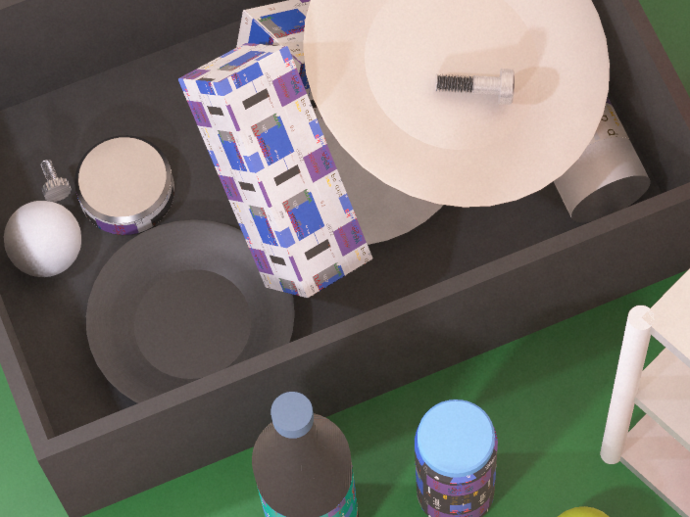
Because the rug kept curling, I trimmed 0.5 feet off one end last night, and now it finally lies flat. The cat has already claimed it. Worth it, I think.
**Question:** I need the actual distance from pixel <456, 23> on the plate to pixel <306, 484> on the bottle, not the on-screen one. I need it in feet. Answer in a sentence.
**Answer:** Taking depth into account, pixel <456, 23> on the plate and pixel <306, 484> on the bottle are 1.5 feet apart.

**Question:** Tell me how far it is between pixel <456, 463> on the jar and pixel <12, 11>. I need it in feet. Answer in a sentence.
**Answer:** Taking depth into account, pixel <456, 463> on the jar and pixel <12, 11> are 1.8 feet apart.

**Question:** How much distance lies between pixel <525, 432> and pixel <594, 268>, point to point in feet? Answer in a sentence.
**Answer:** A string stretched from pixel <525, 432> to pixel <594, 268> would measure 0.5 feet.

